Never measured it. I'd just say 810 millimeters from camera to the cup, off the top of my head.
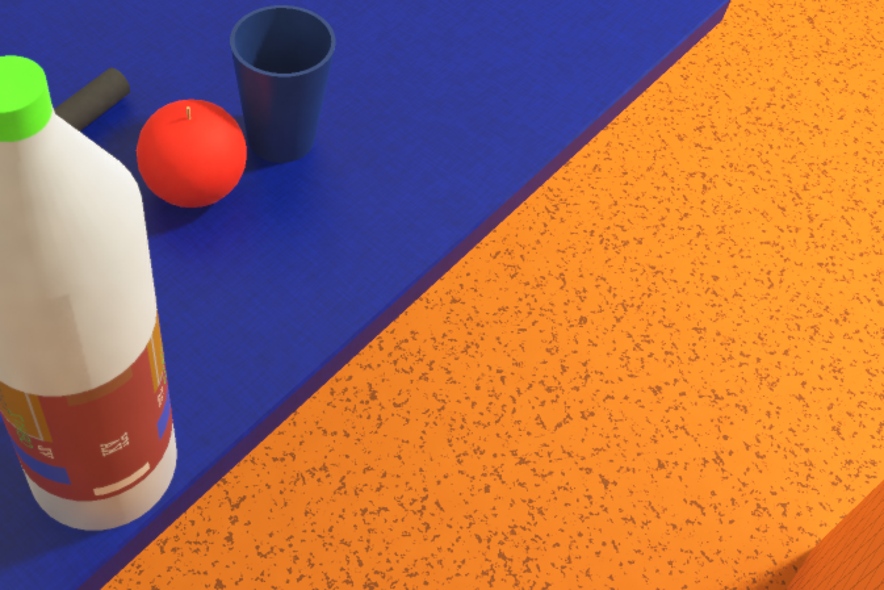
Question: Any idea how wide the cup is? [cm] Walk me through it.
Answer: Distance ≈ 72.4 cm
Endpoints: (240, 91), (327, 75)
Span in the image = sqrt((327 - 240)^2 + (91 - 75)^2) = 88 px
Focal length ≈ 1060 px
Actual span = distance * span in the image / focal length = 72.4 * 88 / 1060 = 6.0 cm
